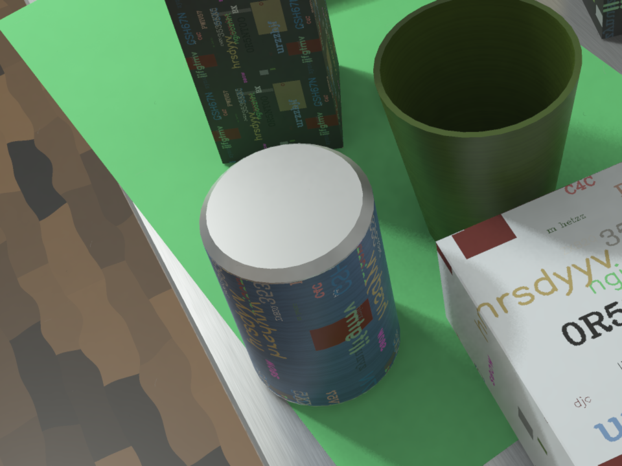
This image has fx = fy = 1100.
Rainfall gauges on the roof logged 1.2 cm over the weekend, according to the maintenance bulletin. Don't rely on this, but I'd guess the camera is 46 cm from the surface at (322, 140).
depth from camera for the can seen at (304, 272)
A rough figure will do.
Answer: about 43 cm
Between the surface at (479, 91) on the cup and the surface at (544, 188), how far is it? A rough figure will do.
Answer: about 7 cm
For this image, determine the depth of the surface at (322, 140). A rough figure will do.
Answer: about 61 cm
